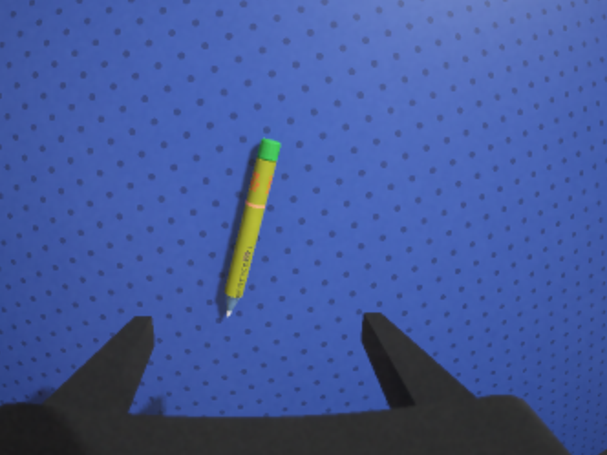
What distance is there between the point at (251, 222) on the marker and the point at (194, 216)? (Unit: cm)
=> 3.5
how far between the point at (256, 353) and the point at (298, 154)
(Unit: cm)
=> 13.1
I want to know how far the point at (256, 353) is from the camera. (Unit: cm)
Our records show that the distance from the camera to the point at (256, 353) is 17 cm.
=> 17
